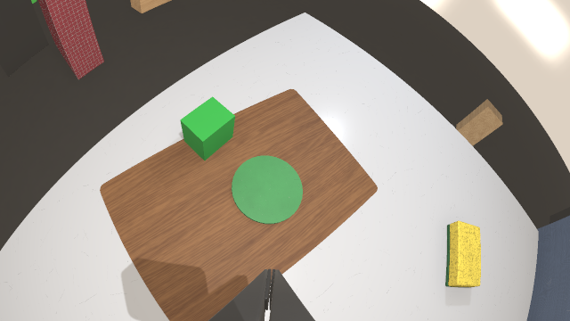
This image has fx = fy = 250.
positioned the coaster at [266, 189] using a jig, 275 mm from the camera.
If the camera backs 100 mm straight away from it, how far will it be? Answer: 375 mm
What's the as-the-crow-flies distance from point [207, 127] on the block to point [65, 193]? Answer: 196 mm
